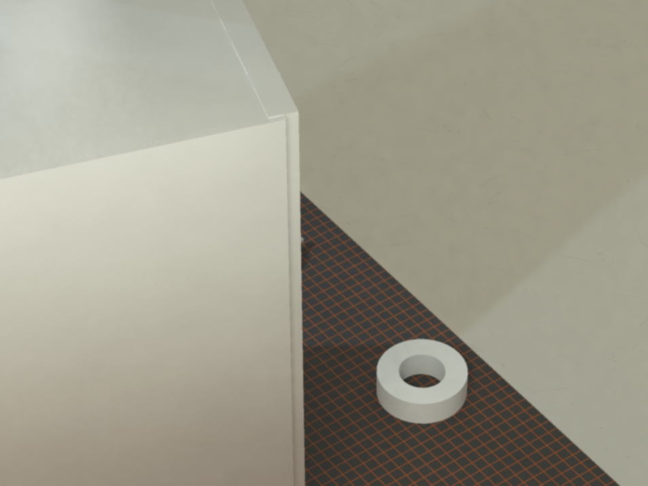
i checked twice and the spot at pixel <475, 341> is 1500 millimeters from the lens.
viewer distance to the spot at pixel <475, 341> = 1500 millimeters.
